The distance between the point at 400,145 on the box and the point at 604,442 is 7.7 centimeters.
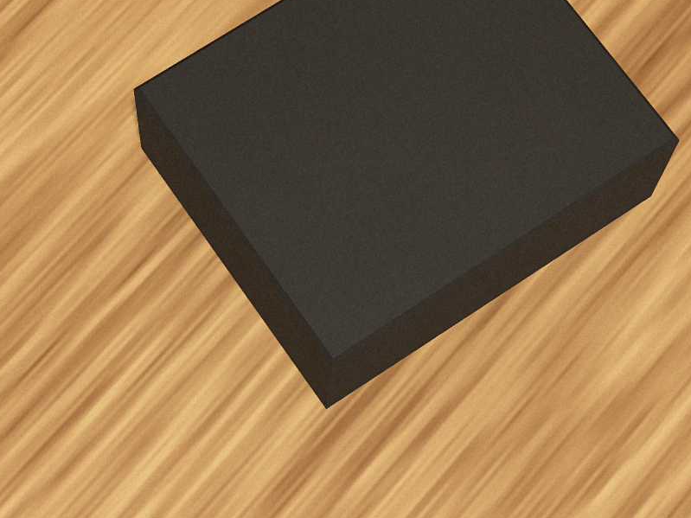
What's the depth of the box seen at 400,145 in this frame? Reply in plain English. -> The distance between the lens and the box seen at 400,145 is 41.1 centimeters.
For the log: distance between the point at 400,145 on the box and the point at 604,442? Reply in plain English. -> As the crow flies, the point at 400,145 on the box to the point at 604,442 is 7.7 centimeters.
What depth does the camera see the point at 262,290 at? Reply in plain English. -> Relative to the camera, the point at 262,290 sits at a depth of 41.3 centimeters.
